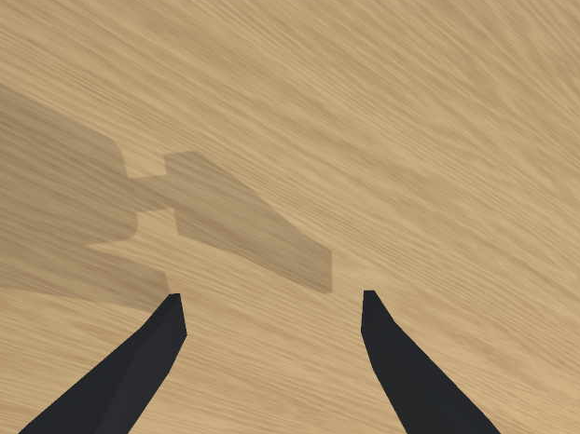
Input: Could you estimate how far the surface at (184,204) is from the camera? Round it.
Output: ~13 centimeters
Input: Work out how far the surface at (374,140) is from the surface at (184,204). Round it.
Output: ~9 centimeters
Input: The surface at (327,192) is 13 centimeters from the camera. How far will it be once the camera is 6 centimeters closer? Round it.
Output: 7 centimeters
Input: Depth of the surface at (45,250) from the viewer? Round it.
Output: ~12 centimeters
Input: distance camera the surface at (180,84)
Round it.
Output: ~11 centimeters
